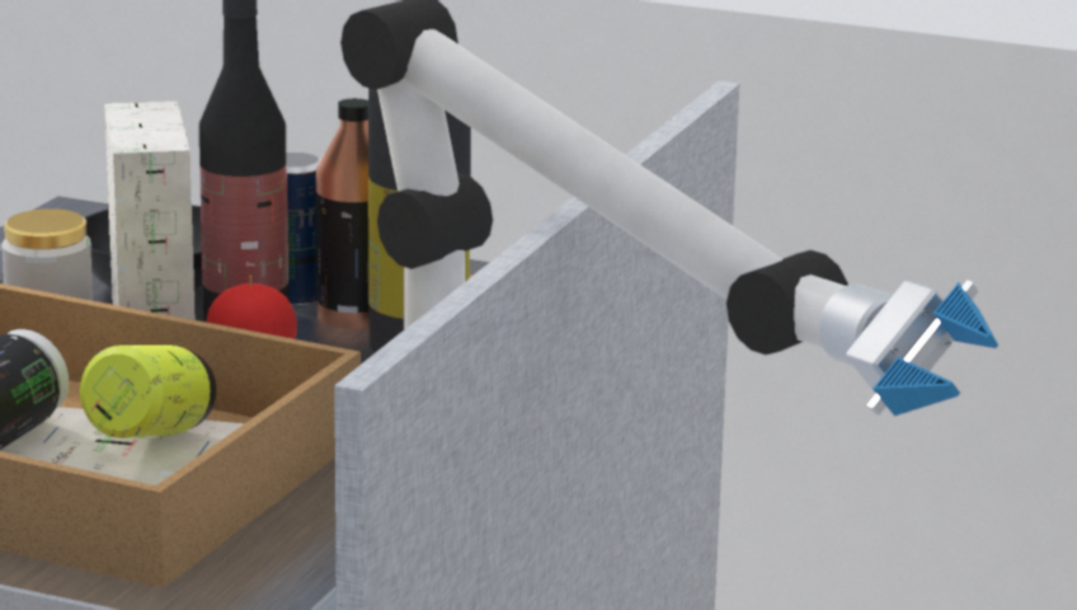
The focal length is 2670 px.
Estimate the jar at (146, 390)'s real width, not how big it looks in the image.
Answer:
I'd estimate 0.2 feet.
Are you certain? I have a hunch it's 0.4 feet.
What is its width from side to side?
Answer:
The jar at (146, 390): about 0.2 feet.
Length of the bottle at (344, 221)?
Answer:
It's about 0.7 feet long.
